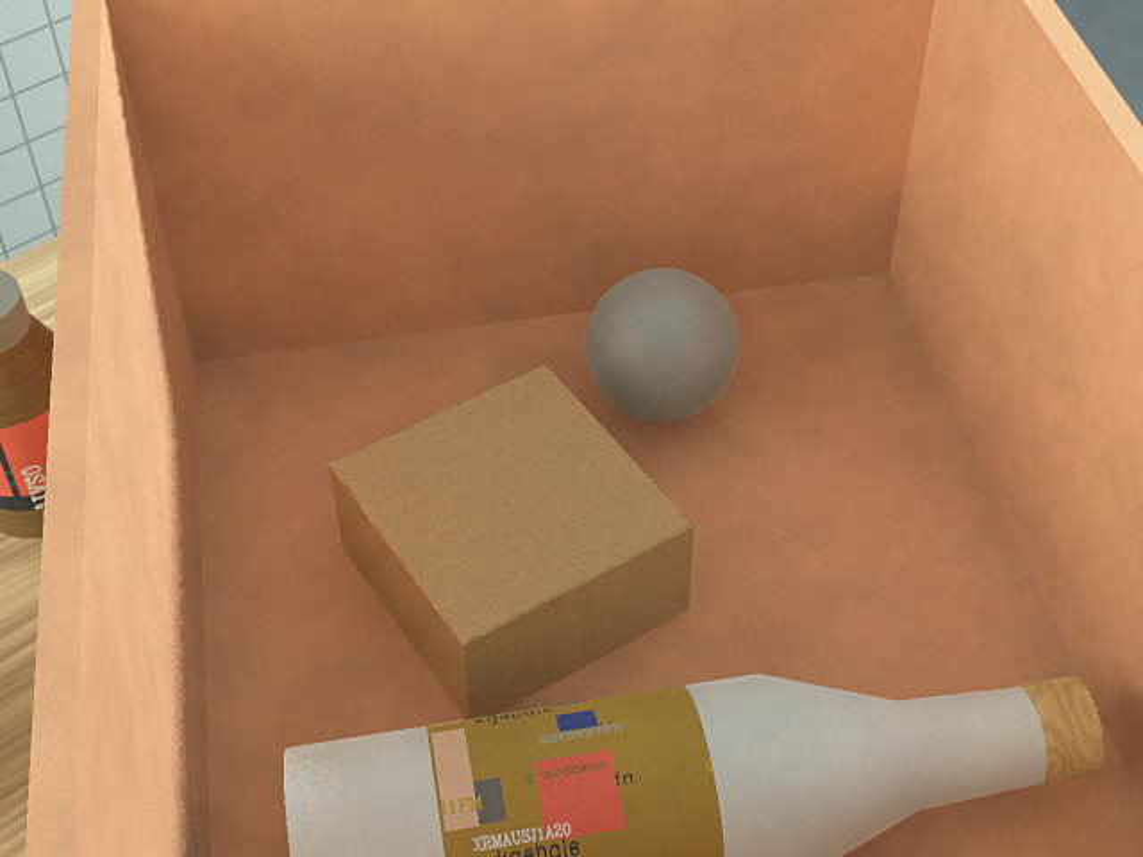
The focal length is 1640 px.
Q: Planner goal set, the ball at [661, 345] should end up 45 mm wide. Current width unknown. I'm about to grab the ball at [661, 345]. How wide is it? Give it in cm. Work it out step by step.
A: Depth: about 59.2 cm
Edges: (586, 345), (738, 345)
Size in pixels = 738 - 586 = 152 px
Real size = depth * size in pixels / focal length = 59.2 * 152 / 1640 = 5.5 cm
